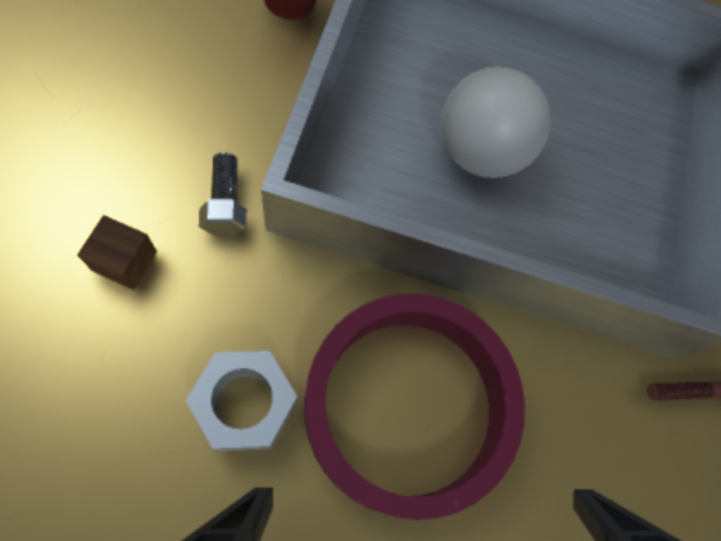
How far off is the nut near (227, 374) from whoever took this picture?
about 0.256 m

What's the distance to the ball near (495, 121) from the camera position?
about 0.272 m

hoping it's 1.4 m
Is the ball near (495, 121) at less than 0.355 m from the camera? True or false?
true

